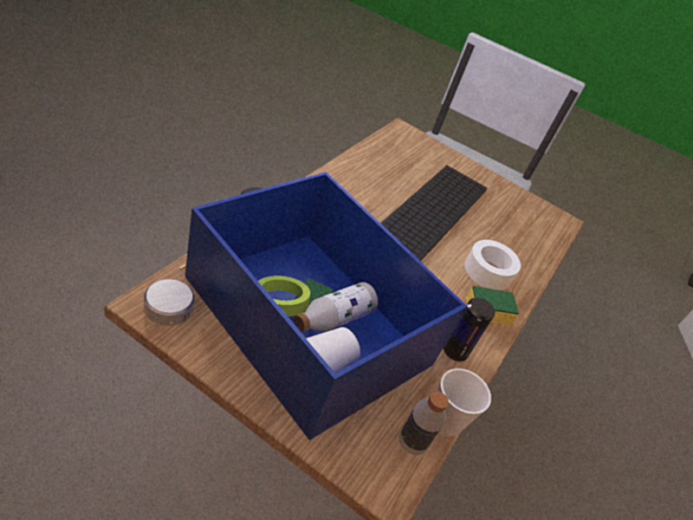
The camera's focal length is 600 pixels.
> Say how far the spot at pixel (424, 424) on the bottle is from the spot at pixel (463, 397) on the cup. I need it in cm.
~14.4 cm
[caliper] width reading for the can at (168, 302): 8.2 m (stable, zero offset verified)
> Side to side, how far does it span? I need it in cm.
I think there's been a mix-up: it looks like 8.2 cm, not 8.2 m.
